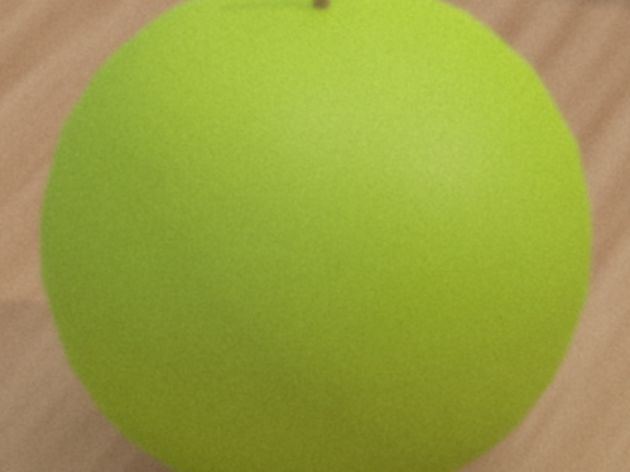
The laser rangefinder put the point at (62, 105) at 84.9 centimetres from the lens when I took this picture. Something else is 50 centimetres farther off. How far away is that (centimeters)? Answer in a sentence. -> That would be 134.9 centimetres.
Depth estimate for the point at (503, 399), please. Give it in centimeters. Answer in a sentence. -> It's 67.2 centimetres away.
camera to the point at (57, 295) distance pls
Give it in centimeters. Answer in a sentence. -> The depth is 68 centimetres.
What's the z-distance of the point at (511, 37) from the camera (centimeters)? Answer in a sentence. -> It's 88.6 centimetres away.
